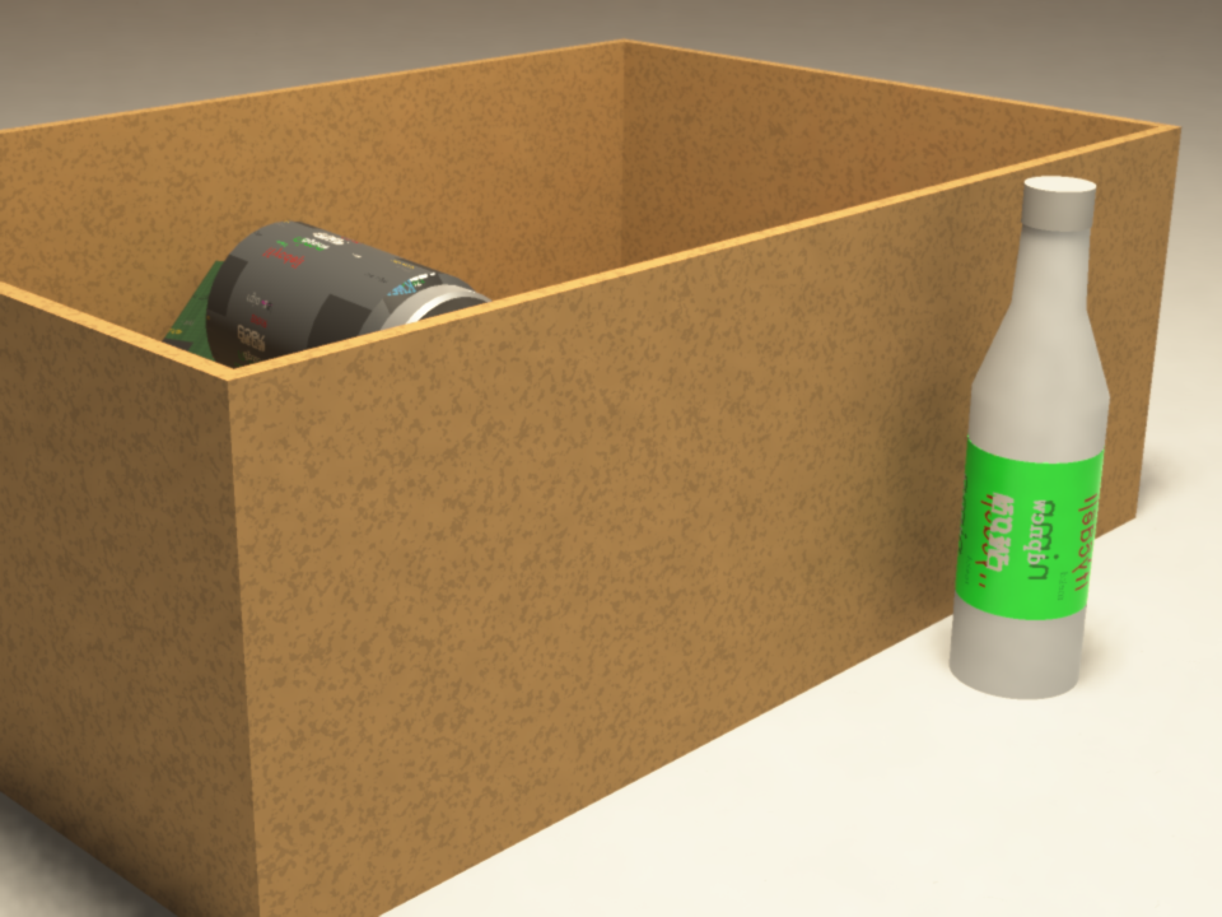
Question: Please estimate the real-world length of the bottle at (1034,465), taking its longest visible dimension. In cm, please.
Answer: It's about 23.5 centimetres long.

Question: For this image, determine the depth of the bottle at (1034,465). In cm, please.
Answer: I'd estimate 84 centimetres.

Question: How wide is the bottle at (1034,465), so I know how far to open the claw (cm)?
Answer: My estimate is 5.9 centimetres.

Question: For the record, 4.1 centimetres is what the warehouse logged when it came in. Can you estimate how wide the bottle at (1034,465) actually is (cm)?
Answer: 4.1 centimetres wide.

